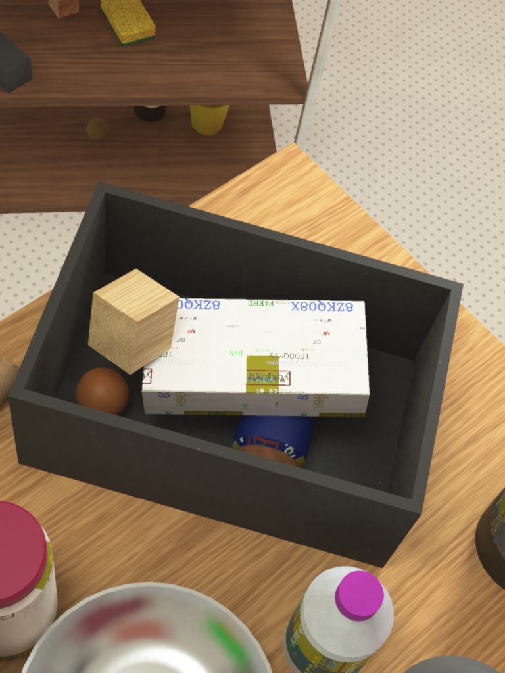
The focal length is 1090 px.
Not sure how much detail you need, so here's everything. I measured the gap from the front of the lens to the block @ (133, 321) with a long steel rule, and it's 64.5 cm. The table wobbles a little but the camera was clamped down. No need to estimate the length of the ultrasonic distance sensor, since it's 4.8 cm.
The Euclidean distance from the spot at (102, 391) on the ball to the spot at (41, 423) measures 6.7 cm.
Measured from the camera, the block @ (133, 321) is 64.5 cm away.
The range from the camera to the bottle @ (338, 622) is 60 cm.
